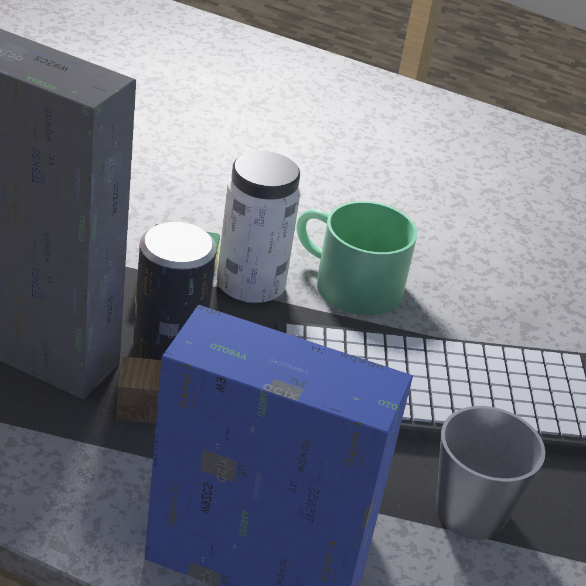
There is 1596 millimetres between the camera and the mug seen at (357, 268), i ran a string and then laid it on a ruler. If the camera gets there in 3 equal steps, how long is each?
Going by the figure you gave, it's 532 millimetres.
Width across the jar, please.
90 millimetres
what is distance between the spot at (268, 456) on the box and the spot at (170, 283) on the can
I get 348 millimetres.
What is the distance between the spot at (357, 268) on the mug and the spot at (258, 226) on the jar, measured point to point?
Straight line: 144 millimetres.
